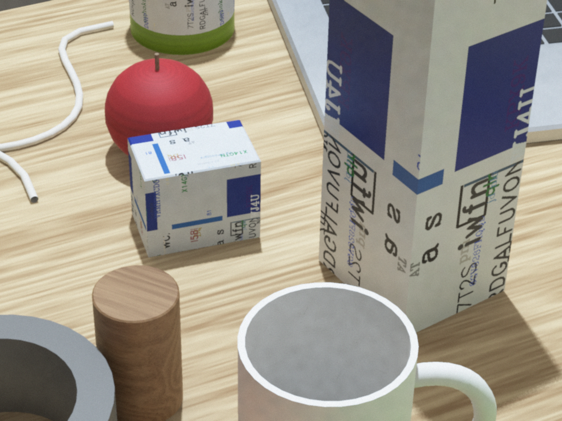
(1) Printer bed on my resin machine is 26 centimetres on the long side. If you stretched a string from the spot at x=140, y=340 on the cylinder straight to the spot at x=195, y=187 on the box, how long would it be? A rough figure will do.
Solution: ~13 centimetres
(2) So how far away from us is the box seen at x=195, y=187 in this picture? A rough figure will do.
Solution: ~77 centimetres
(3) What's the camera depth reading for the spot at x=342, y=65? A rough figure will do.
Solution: ~70 centimetres
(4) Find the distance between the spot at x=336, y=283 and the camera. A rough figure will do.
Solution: ~64 centimetres
